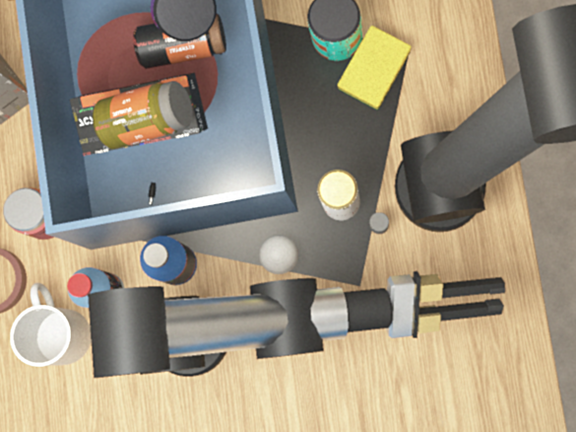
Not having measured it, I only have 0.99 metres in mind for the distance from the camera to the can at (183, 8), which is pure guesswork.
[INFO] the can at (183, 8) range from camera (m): 1.55
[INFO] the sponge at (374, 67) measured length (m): 0.11
